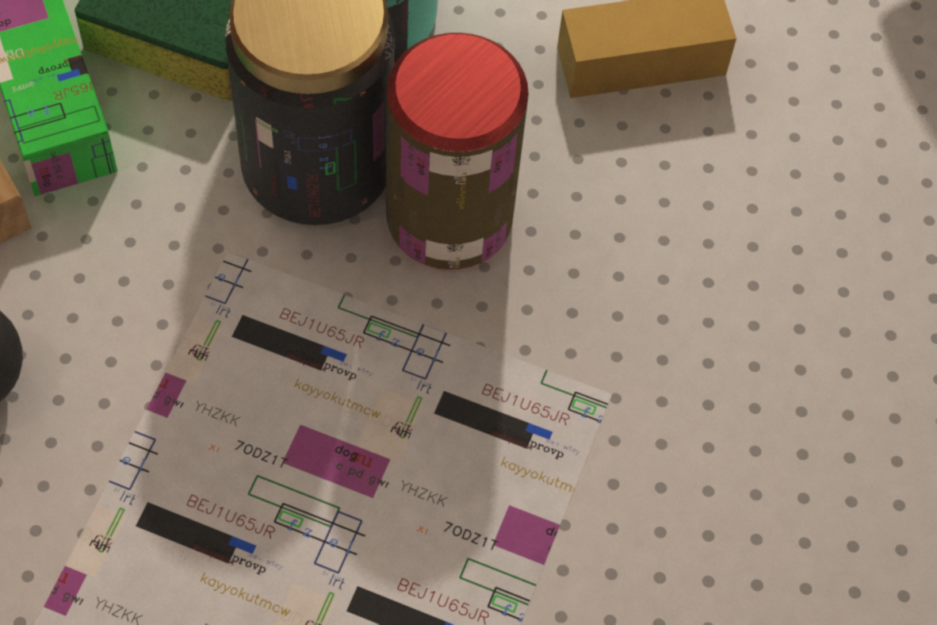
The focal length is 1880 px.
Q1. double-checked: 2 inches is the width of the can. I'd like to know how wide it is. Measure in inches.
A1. 2 inches

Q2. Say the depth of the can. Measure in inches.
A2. 27.2 inches

